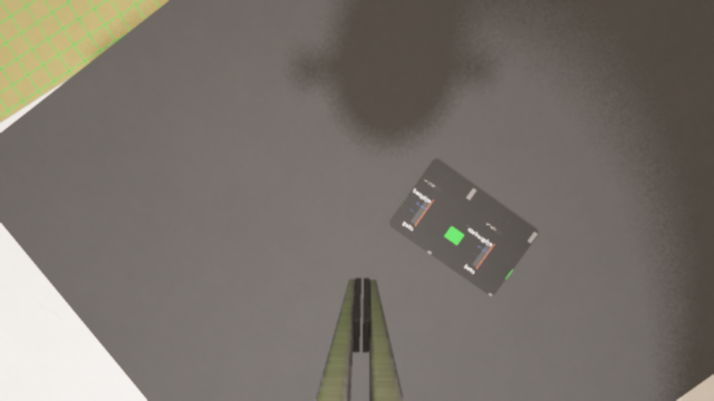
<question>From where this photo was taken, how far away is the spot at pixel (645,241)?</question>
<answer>The depth of the spot at pixel (645,241) is 22 cm.</answer>
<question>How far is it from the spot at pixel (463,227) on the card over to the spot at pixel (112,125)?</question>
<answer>Measured in 3D, the distance from the spot at pixel (463,227) on the card to the spot at pixel (112,125) is 24 cm.</answer>
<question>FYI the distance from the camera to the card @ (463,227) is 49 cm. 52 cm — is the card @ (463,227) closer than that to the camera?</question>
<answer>Yes</answer>
